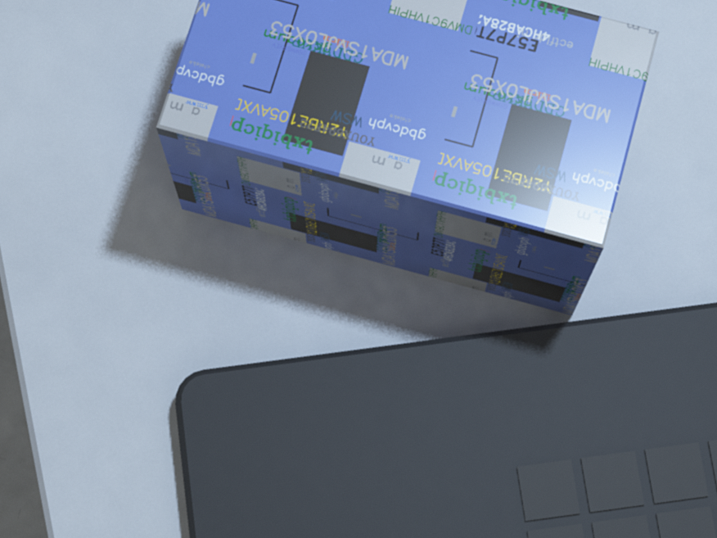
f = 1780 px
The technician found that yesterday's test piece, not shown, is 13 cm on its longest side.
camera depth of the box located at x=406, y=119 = 48.5 cm
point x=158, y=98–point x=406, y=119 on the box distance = 11.3 cm
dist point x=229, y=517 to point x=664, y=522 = 12.6 cm
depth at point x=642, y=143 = 56.2 cm
